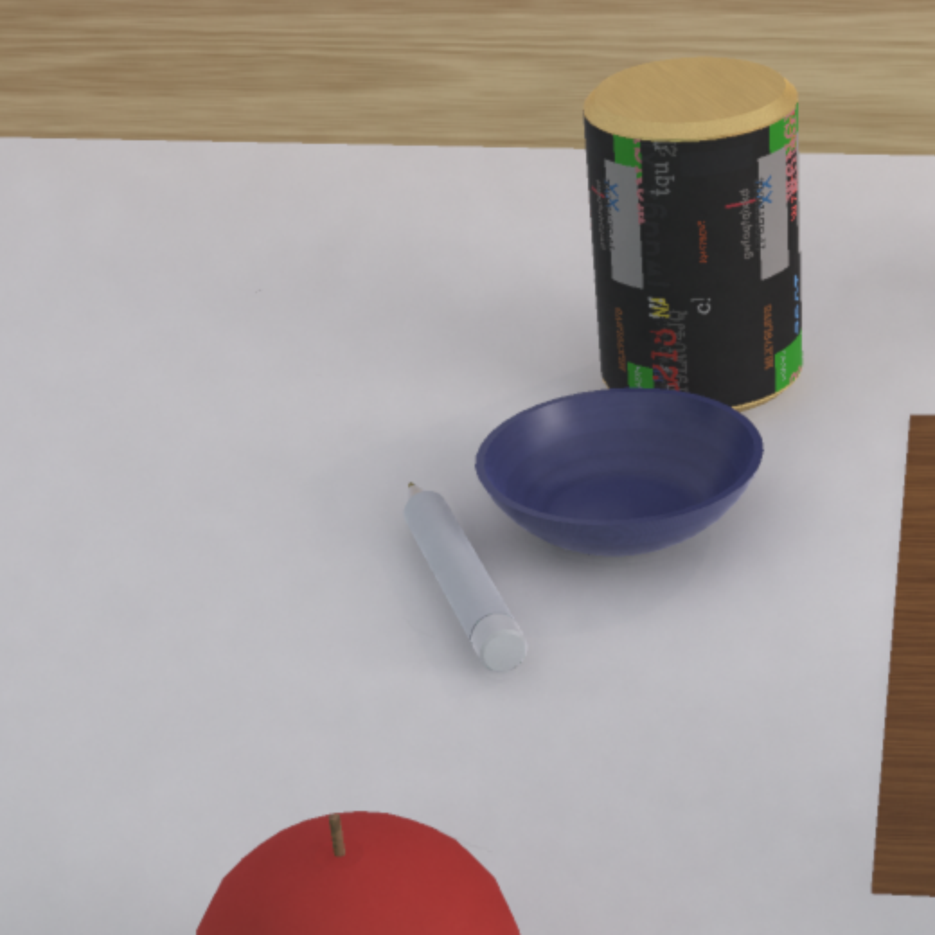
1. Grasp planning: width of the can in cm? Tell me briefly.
7.2 cm
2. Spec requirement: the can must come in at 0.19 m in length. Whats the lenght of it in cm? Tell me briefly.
11.7 cm.
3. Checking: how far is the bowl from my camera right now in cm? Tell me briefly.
Estimated at 79.1 cm.
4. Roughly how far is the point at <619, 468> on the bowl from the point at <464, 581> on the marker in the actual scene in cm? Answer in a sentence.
The distance is about 9.7 cm.
